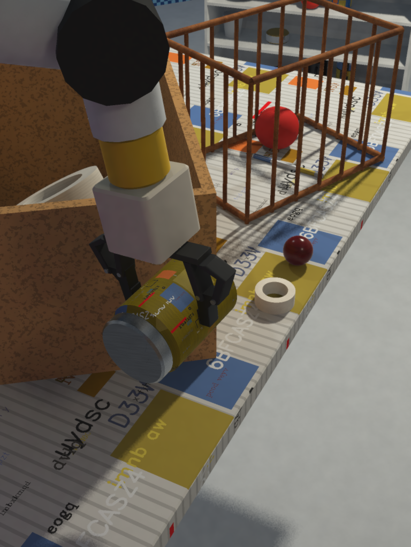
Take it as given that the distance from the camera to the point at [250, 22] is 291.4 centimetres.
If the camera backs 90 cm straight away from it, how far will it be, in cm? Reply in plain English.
It works out to 381.4 cm.
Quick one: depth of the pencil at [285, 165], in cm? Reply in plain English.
The pencil at [285, 165] is at a depth of 120.9 cm.
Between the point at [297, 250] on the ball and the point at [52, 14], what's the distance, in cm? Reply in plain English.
The vector from the point at [297, 250] on the ball to the point at [52, 14] has a length of 55.6 cm.
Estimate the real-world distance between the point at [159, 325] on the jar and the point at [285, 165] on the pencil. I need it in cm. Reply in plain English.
A string stretched from the point at [159, 325] on the jar to the point at [285, 165] on the pencil would measure 65.1 cm.
